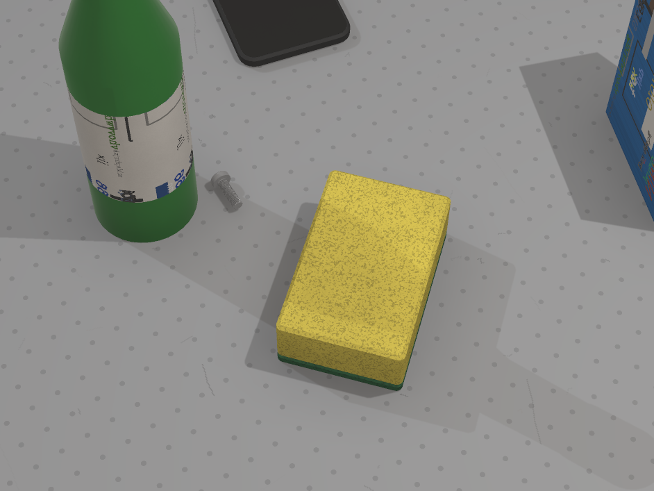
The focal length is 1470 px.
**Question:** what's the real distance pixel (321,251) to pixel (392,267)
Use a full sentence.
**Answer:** The segment joining pixel (321,251) and pixel (392,267) has a length of 3.9 cm.

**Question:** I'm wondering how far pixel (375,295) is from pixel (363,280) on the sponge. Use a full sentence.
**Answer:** Measured point to point, pixel (363,280) on the sponge and pixel (375,295) are 1.1 cm apart.

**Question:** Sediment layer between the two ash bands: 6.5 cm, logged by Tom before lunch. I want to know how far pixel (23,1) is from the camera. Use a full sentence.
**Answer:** Pixel (23,1) sits 92.9 cm from the camera.

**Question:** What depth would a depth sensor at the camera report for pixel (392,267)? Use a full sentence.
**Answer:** Pixel (392,267) is at a depth of 77.9 cm.

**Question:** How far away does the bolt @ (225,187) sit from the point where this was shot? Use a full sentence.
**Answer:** The bolt @ (225,187) is at a depth of 84.1 cm.

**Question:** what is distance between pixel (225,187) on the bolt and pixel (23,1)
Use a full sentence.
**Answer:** In the real scene, pixel (225,187) on the bolt and pixel (23,1) are separated by 20.1 cm, point to point.

